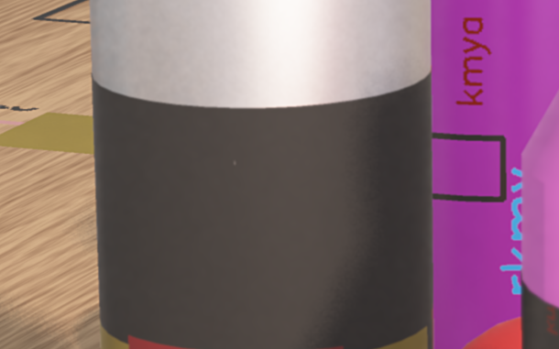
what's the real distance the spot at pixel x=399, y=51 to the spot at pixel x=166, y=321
0.059 m
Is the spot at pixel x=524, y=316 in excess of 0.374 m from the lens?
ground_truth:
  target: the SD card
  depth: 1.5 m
yes
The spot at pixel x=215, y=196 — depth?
0.584 m
